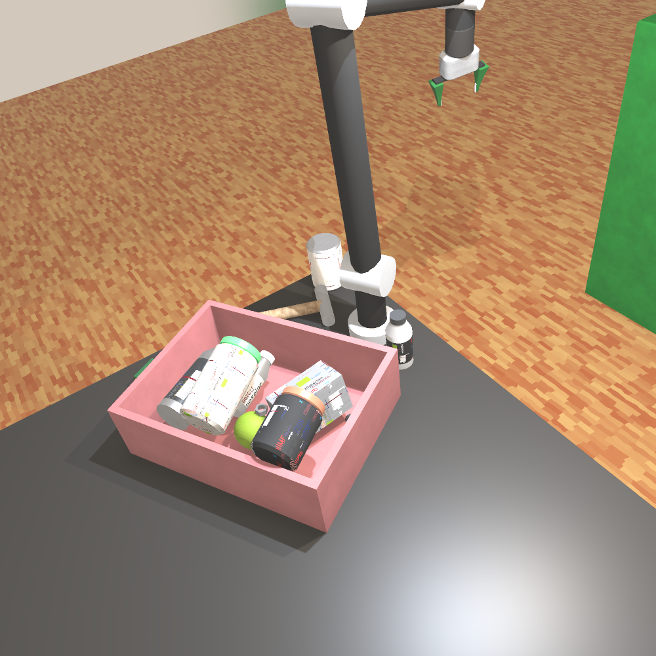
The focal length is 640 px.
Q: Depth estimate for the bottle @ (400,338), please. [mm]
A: 1166
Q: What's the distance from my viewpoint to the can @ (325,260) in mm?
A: 1358
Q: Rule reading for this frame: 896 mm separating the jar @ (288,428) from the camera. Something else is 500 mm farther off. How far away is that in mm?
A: 1396
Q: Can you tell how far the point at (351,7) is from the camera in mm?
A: 789
